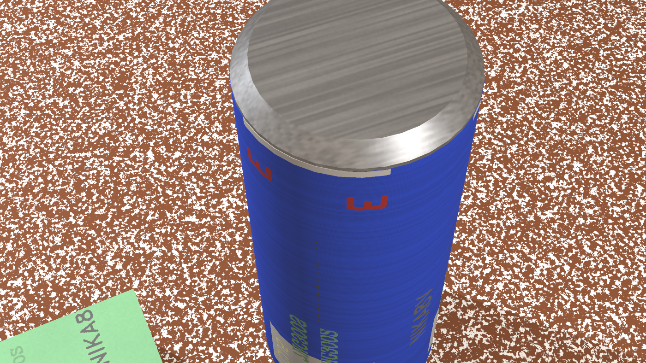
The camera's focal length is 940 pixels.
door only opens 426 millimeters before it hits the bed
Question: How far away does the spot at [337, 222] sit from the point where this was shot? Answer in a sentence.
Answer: Along the camera's viewing axis, the spot at [337, 222] is 198 millimeters out.

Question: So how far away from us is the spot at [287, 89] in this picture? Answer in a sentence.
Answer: The z-distance from the camera to the spot at [287, 89] is 188 millimeters.

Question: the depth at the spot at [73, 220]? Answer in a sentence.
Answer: The camera is separated from the spot at [73, 220] by 329 millimeters.

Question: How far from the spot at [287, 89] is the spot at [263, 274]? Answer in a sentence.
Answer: Taking depth into account, the spot at [263, 274] and the spot at [287, 89] are 72 millimeters apart.

